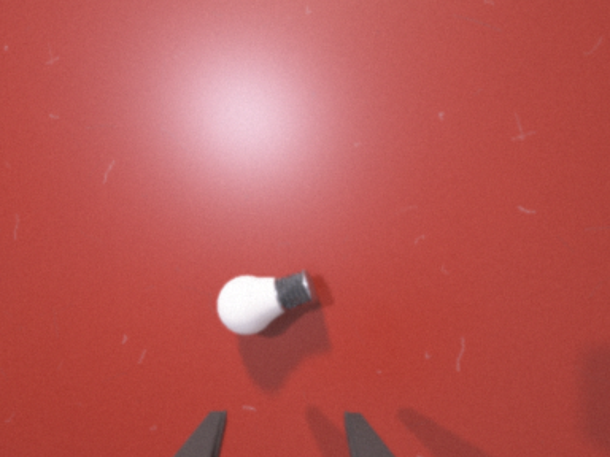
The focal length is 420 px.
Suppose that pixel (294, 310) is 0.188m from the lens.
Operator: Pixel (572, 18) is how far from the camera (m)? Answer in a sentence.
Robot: The camera is separated from pixel (572, 18) by 0.164m.
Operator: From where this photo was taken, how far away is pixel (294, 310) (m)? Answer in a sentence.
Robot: The distance between the lens and pixel (294, 310) is 0.188m.
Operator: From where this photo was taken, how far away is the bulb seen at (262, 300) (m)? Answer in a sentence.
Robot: In camera coordinates, the bulb seen at (262, 300) has a depth of 0.169m.
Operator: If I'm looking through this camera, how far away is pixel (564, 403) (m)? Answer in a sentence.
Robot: Pixel (564, 403) has a depth from the camera of 0.167m.
